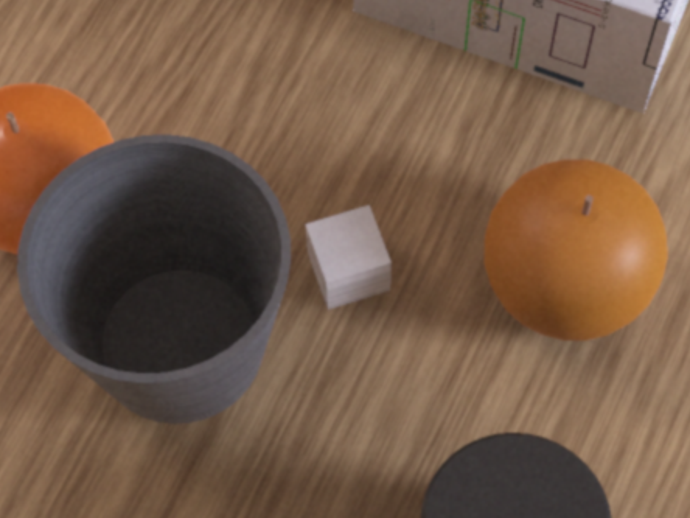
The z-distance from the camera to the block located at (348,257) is 22.6 inches.
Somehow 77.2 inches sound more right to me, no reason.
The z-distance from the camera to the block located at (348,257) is 22.6 inches.
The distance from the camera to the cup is 23.3 inches.
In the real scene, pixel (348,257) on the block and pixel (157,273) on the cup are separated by 2.9 inches, point to point.
